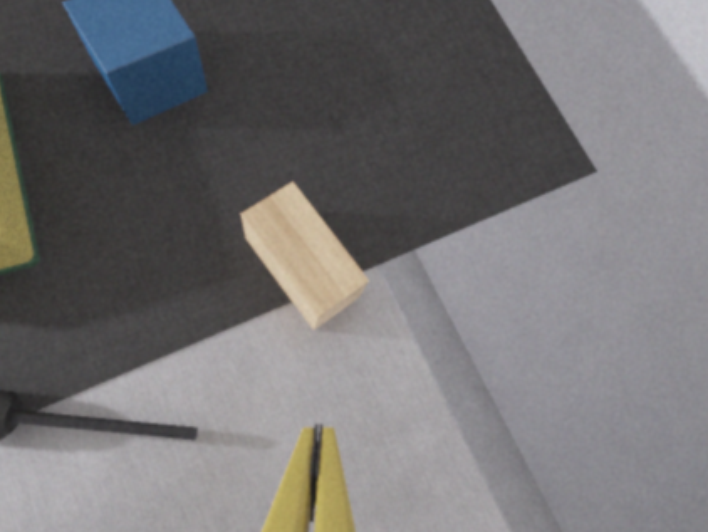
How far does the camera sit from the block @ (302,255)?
233 mm
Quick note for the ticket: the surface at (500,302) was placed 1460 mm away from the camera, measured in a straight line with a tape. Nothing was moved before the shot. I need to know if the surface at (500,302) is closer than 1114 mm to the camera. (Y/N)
N
